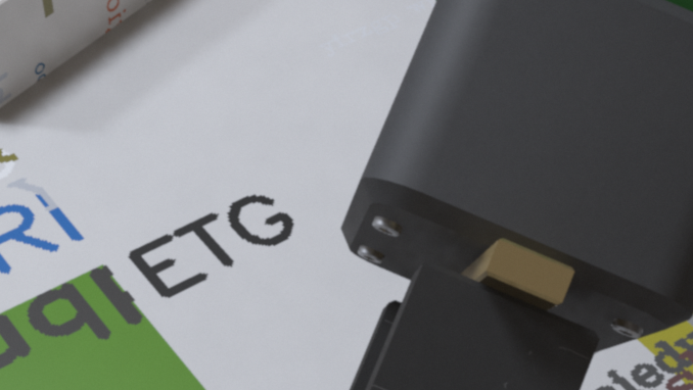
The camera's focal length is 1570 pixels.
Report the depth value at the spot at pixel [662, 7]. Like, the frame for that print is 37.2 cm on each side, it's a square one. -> The depth is 24.8 cm.
